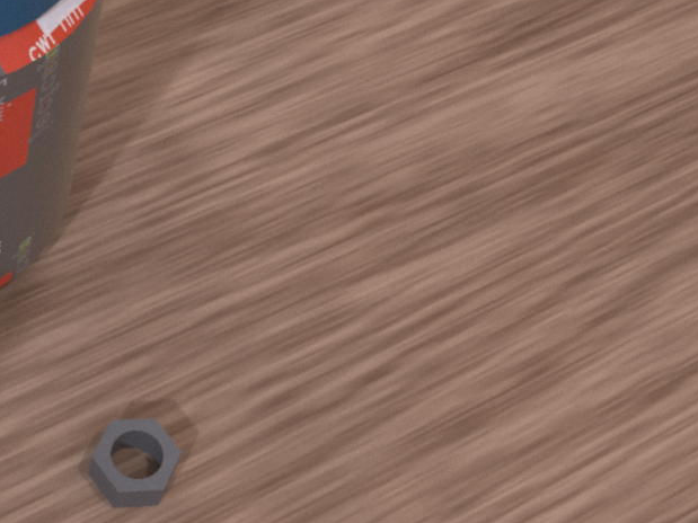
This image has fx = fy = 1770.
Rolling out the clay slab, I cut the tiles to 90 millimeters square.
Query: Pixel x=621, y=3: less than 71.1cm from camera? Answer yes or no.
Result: yes
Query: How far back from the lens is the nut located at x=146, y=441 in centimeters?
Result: approx. 36.8cm
